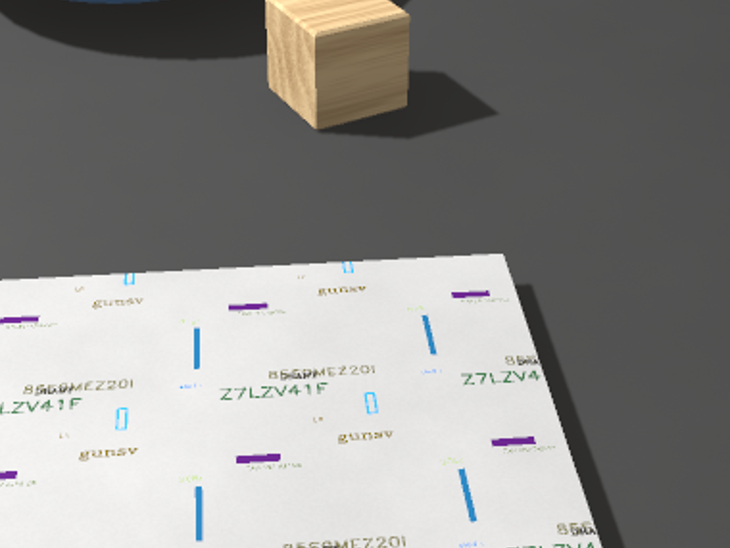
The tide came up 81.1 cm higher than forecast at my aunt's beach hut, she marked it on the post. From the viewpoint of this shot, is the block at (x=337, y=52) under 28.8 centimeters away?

No

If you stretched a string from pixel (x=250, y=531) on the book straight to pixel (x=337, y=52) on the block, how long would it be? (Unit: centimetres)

Approx. 19.6 centimeters

